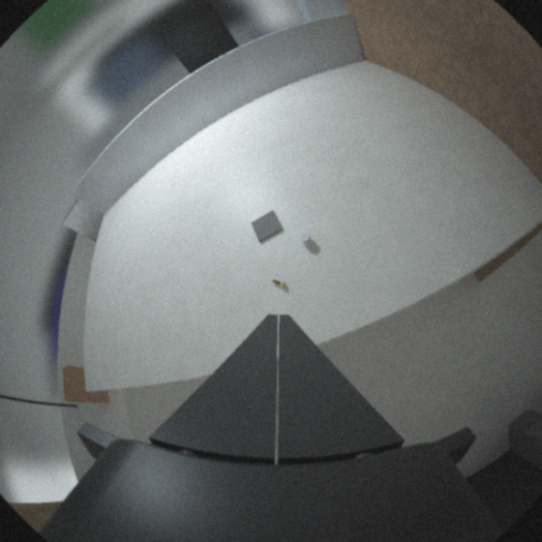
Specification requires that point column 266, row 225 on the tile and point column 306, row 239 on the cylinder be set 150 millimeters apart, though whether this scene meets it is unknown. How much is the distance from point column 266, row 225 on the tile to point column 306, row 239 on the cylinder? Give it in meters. 0.115 m
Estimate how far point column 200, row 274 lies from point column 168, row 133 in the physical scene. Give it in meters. 0.857 m
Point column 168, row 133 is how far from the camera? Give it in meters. 0.873 m
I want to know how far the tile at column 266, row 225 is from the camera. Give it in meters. 0.5 m
